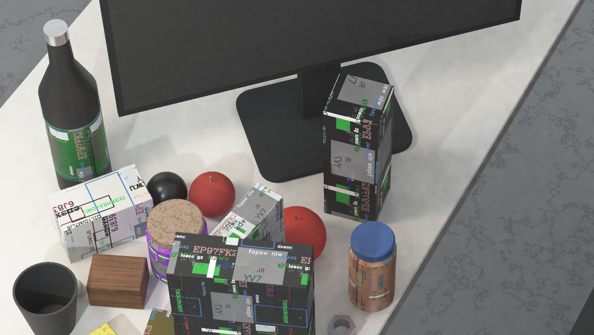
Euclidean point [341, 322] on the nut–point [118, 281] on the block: 0.29 metres
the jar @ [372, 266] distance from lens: 2.03 metres
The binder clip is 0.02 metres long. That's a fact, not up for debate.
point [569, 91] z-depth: 3.2 metres
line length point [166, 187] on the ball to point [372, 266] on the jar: 0.32 metres
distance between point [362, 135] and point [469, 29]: 0.28 metres
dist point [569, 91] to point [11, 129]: 1.29 metres
